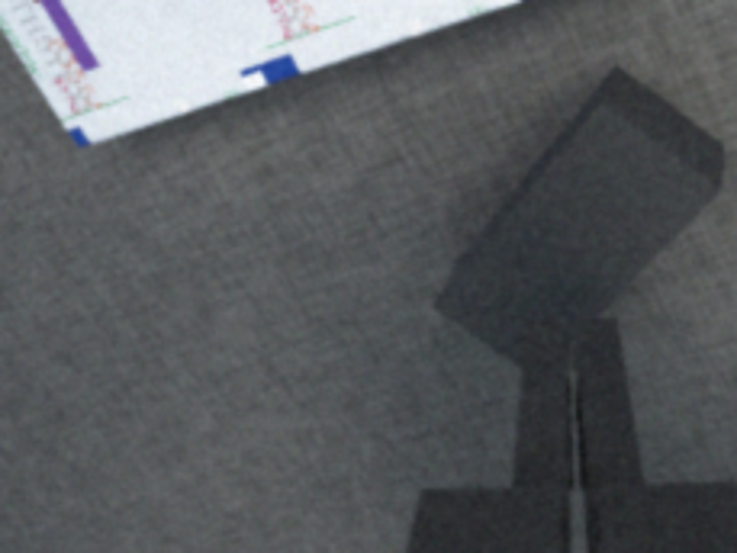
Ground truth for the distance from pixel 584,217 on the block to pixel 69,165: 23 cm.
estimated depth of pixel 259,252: 38 cm
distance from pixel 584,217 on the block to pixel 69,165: 23 cm
